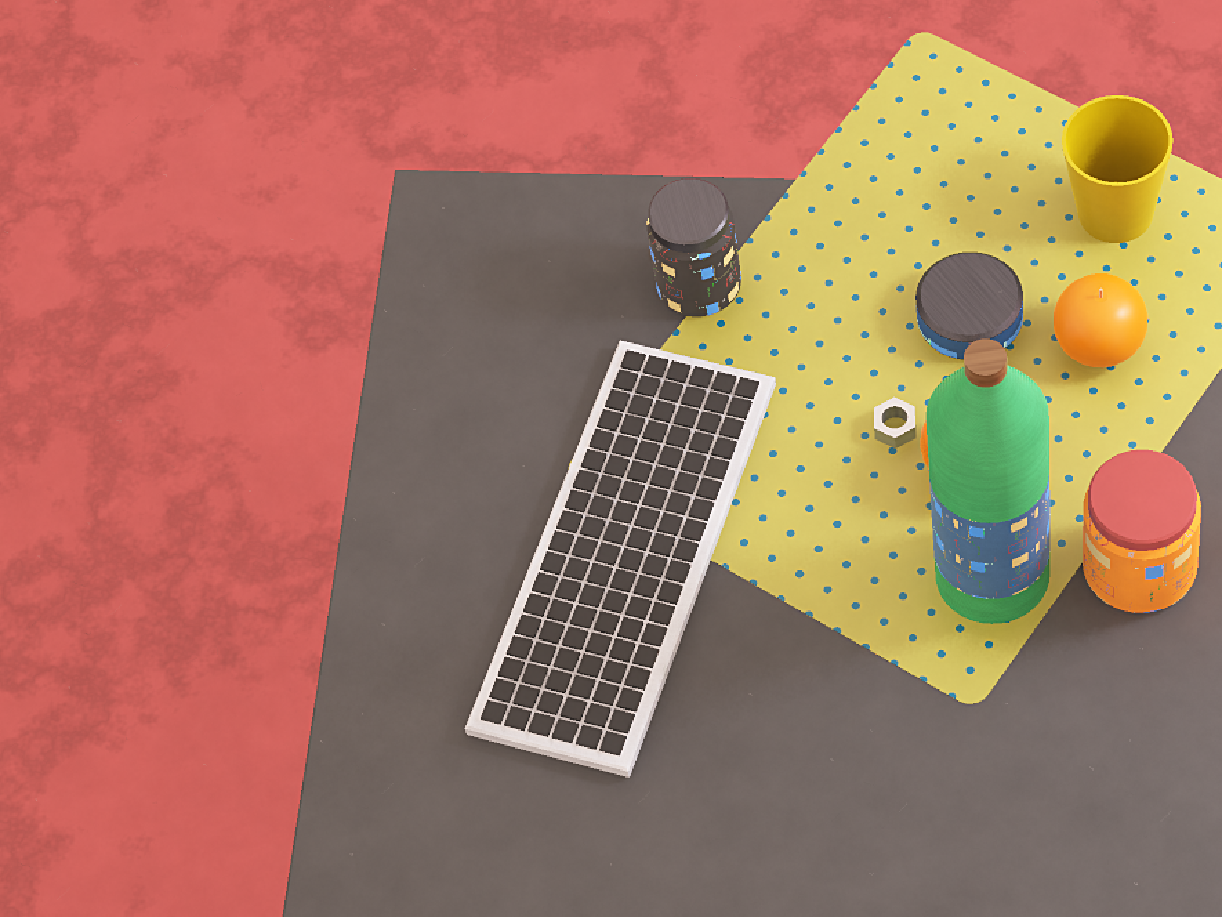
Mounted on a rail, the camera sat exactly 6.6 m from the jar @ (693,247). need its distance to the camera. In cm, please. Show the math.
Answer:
Depth ~ 660.0 cm (from the question)
No estimate is needed, so the answer is 660.0 cm.
